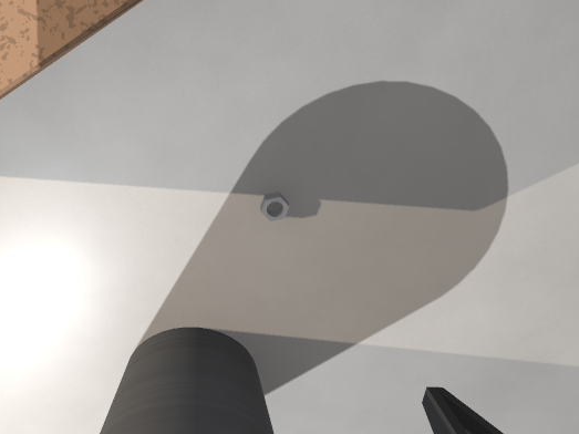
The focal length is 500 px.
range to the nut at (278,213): 19.7 cm
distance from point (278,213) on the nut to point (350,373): 9.7 cm
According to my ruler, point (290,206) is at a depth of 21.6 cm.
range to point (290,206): 21.6 cm
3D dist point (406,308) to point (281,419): 9.5 cm
